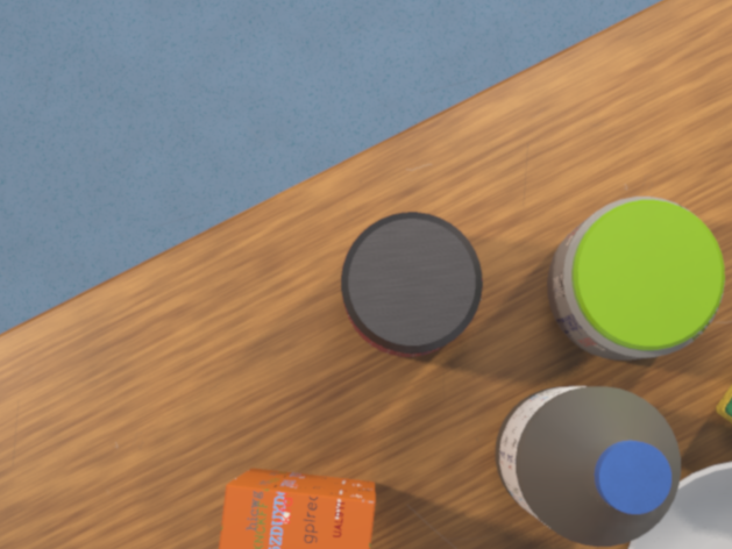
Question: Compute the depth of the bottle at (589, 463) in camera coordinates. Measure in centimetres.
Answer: Maybe 81.4 cm.

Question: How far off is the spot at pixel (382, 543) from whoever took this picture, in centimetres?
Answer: I'd say 107.2 cm.

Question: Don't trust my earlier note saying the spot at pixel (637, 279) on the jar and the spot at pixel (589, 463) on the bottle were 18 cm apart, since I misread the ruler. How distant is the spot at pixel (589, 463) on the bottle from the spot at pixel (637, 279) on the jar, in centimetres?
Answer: I get 17.5 cm.

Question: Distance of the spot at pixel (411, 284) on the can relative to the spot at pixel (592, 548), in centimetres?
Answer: It's about 21.1 cm.

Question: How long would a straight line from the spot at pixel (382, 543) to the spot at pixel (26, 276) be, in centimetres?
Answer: Just about 94.2 cm.

